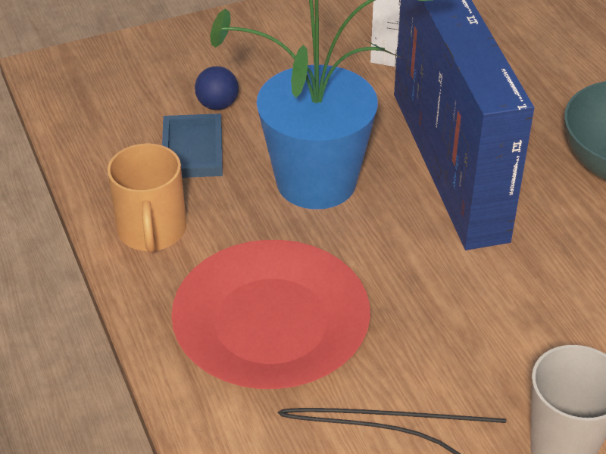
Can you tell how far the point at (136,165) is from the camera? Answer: 136.9 cm
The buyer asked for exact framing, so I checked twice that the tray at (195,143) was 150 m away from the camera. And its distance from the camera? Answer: Roughly 149.1 cm. The 150 m figure must have the wrong number or unit.
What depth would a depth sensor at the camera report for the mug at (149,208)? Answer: 129.5 cm
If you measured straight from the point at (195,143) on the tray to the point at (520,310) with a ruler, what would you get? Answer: 46.5 cm
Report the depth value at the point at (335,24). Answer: 168 cm
